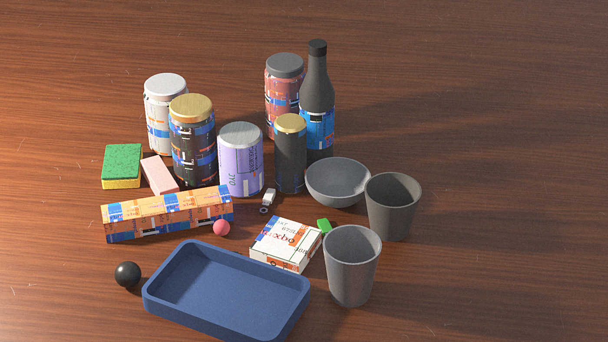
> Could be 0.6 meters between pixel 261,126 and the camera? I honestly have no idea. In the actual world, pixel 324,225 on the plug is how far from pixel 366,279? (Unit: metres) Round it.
0.2
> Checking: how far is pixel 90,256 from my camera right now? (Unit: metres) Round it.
1.4
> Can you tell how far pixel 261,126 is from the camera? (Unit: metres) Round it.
1.7
